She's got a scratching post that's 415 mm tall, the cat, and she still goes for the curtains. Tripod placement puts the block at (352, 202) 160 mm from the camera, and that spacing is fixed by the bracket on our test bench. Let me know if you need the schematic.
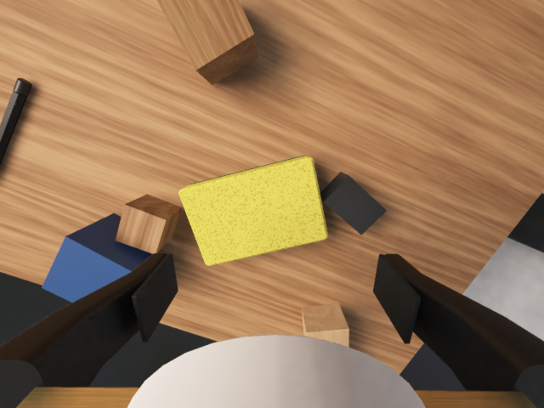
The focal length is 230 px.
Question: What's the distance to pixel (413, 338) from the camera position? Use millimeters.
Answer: 220 millimeters

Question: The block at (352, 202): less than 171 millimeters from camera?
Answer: Yes

